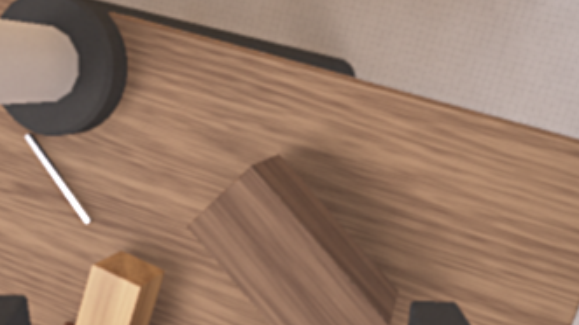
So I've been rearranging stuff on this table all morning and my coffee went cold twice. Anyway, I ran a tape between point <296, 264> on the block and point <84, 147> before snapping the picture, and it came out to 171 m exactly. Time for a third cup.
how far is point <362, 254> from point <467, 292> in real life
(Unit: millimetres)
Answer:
61 mm
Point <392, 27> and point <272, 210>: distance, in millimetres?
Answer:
997 mm
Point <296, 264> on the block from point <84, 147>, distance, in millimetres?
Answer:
I think there's been a mix-up: it looks like 171 mm, not 171 m.
